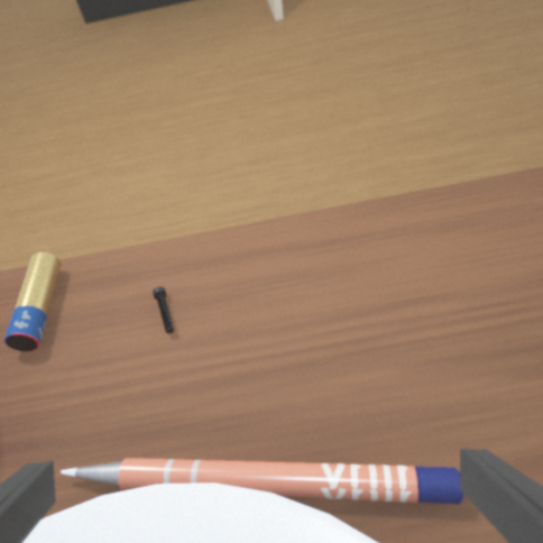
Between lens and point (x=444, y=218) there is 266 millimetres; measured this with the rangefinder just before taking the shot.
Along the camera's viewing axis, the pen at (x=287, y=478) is 170 millimetres out.
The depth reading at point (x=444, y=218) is 266 millimetres.
